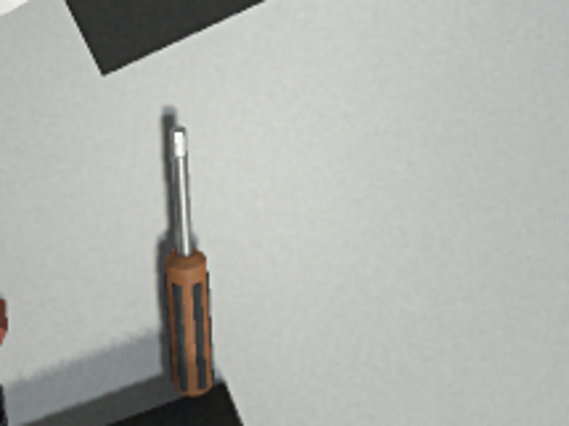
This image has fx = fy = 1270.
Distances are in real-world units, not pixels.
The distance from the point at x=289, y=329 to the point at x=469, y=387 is 8.6 cm.
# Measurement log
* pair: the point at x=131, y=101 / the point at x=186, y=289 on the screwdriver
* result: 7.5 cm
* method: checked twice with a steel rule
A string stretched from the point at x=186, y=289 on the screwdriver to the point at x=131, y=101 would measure 7.5 cm.
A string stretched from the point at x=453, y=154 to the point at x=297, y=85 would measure 6.9 cm.
